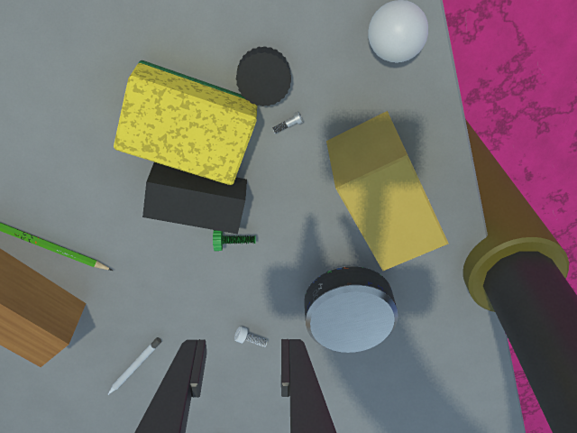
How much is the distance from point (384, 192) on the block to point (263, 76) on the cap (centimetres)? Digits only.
11.8
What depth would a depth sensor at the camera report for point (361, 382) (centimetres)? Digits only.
58.5
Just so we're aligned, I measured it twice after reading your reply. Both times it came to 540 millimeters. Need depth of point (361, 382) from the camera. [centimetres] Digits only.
54
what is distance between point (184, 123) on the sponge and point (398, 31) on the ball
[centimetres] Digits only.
14.3
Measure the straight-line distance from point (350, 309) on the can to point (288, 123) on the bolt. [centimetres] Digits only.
16.5
